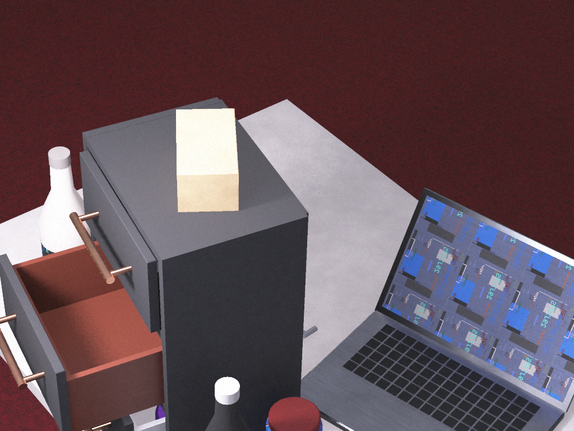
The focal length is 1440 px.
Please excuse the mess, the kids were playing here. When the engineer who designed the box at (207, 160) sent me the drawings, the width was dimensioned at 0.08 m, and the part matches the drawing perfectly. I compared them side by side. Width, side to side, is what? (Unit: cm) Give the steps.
True size = 8.0 cm (as stated)
Answer: 8.0 cm
